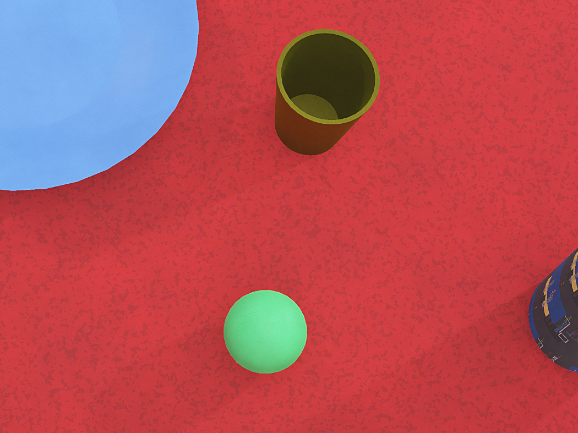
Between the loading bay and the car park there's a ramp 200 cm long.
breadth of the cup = 6.5 cm
